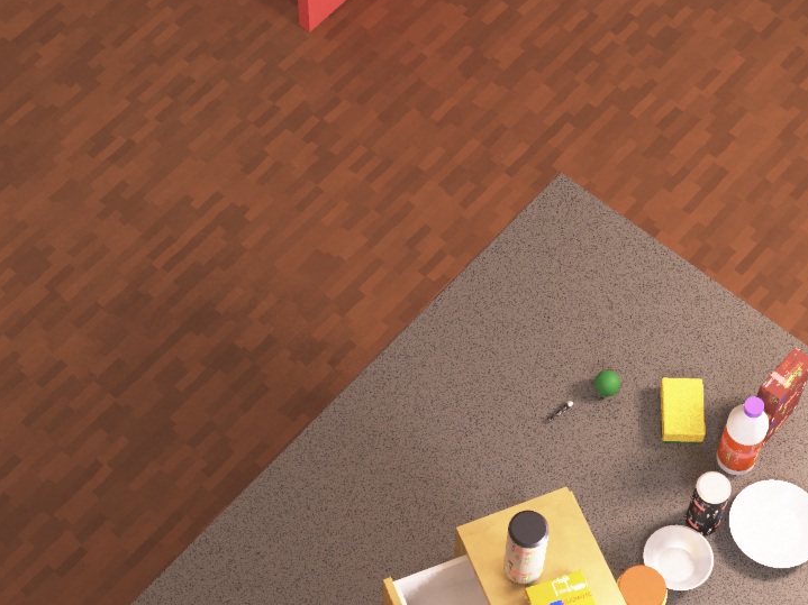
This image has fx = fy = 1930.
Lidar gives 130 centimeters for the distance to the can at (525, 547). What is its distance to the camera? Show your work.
Depth ≈ 130.0 cm (your figure)
There's nothing to calculate: the depth is 130.0 cm.
